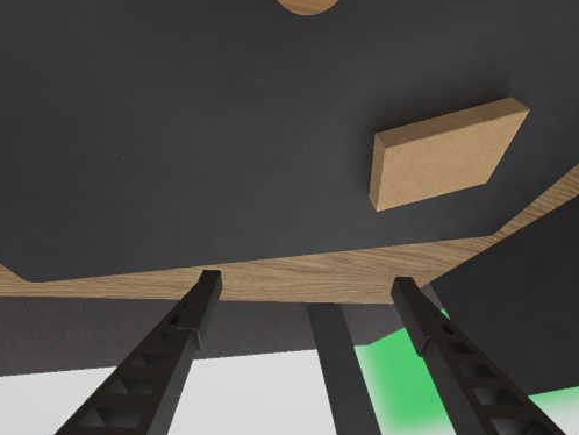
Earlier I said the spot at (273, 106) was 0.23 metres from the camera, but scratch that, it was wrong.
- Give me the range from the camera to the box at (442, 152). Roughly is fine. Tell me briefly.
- The camera sees the box at (442, 152) at a depth of 0.21 metres.
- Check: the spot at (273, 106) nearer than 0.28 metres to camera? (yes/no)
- Yes
